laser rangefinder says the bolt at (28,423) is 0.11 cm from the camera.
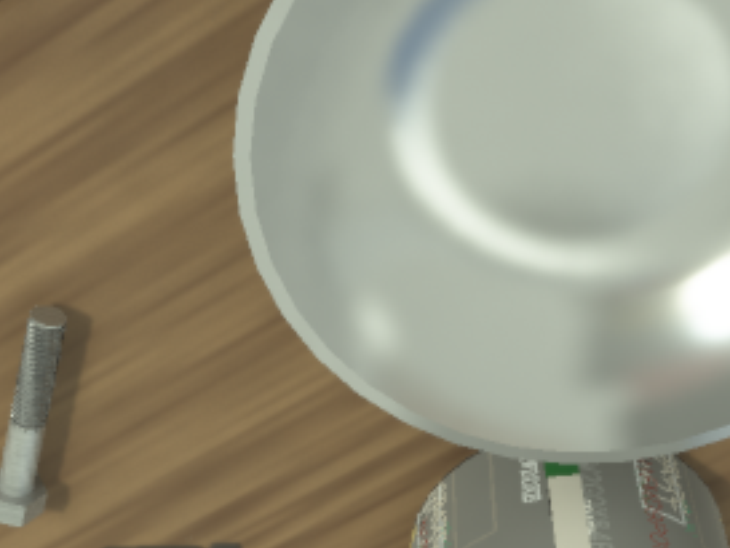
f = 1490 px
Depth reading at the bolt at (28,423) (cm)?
0.11 cm can't be right. It looks like about 32.5 cm.
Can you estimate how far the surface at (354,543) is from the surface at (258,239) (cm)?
Around 10.8 cm.
